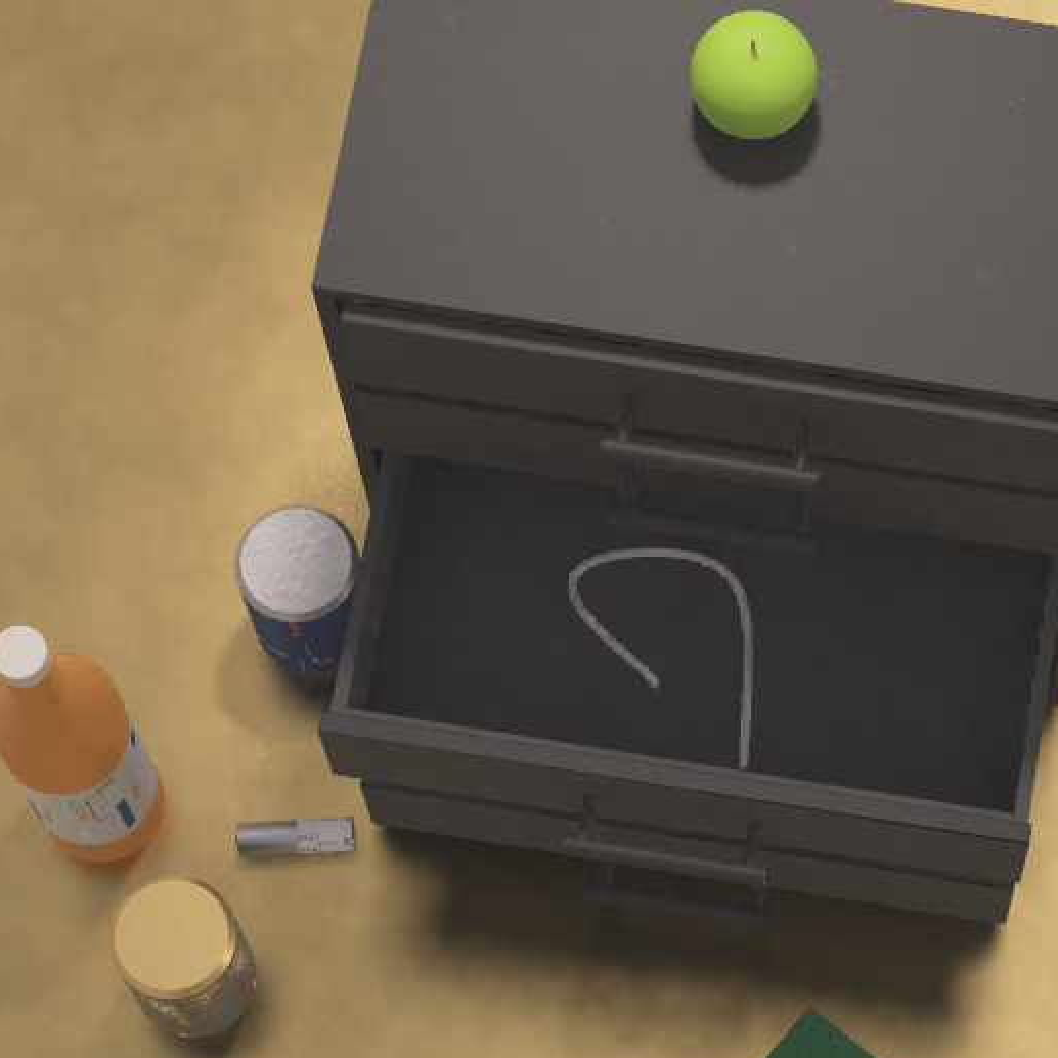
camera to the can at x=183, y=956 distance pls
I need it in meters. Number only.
2.38
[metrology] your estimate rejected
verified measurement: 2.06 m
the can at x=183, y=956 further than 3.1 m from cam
No
